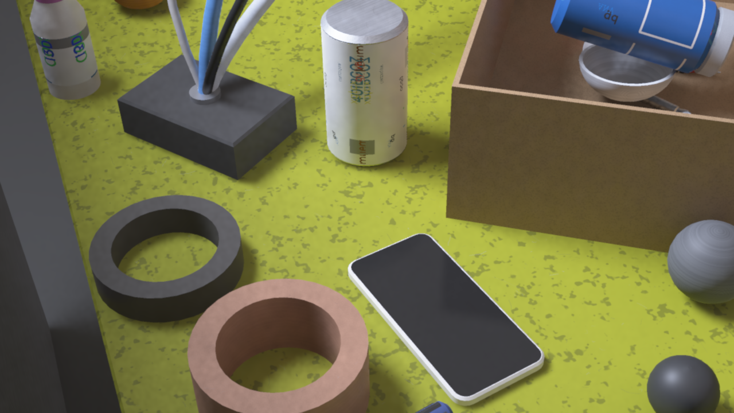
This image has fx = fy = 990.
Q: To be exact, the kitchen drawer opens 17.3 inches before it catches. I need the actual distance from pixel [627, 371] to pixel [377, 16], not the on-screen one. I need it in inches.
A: 12.3 inches
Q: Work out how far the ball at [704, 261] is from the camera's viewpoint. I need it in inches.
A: 25.6 inches
